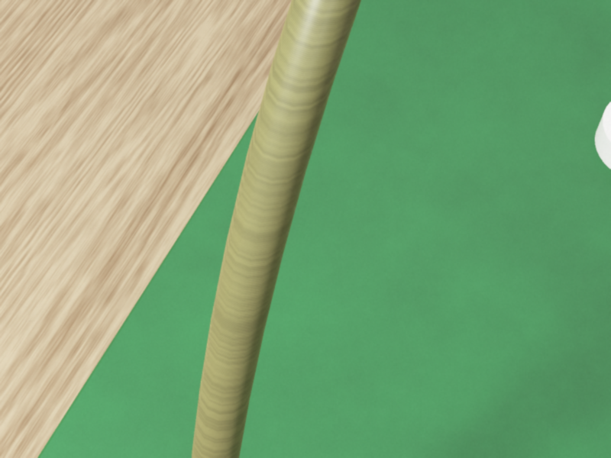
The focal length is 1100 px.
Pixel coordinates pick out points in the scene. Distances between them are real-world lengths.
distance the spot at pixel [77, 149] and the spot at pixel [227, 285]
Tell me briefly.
Straight line: 1289 millimetres.
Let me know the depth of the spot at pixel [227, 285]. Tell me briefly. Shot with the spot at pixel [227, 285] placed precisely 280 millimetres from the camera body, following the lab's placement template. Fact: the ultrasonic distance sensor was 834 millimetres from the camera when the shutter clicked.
280 millimetres from the camera.
